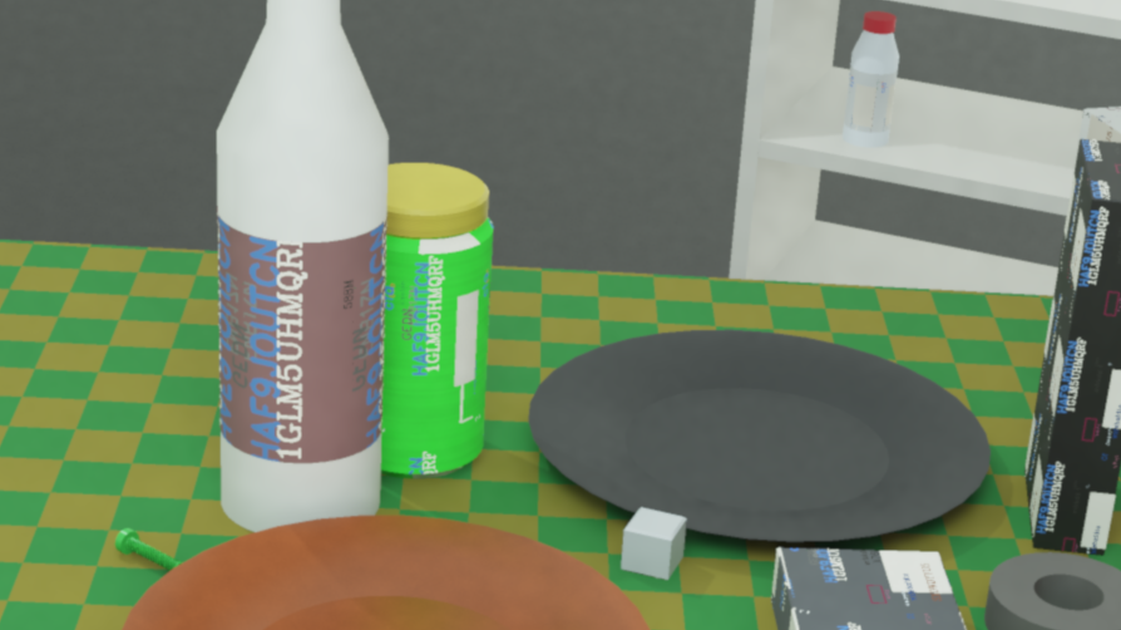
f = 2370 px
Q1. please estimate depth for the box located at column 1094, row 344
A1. 1099 millimeters

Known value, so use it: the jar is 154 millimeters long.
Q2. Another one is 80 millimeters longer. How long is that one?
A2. 234 millimeters

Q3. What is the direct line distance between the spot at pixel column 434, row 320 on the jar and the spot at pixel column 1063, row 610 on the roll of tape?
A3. 328 millimeters

